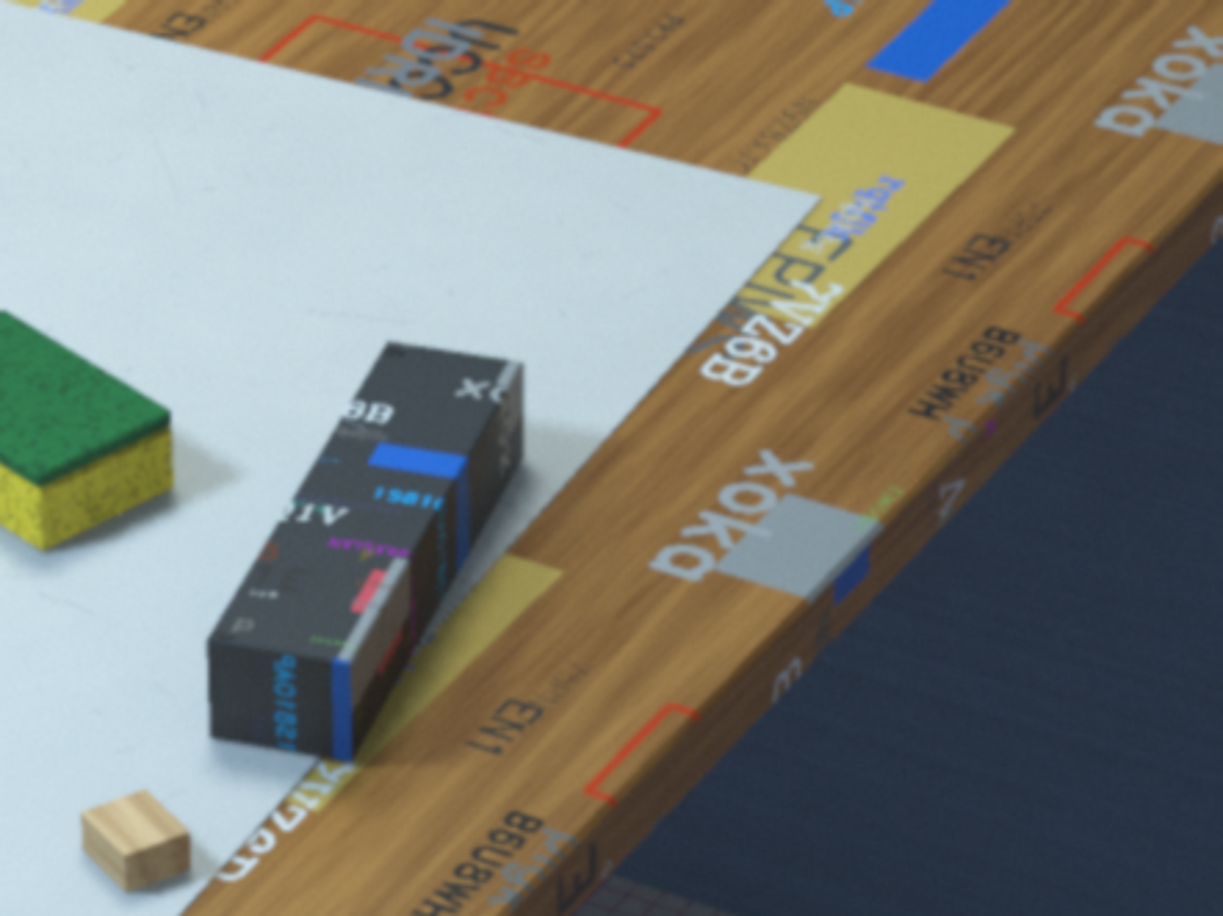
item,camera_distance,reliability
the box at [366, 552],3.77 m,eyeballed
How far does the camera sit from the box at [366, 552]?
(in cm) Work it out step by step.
Actual span ~ 6.0 cm
Edges: (288, 506), (445, 594)
Apparent span = sqrt((445 - 288)**2 + (594 - 506)**2) = 180 px
Focal length ~ 7230 px
Distance = focal length * actual span / apparent span = 7230 * 6.0 / 180 = 241.0 cm
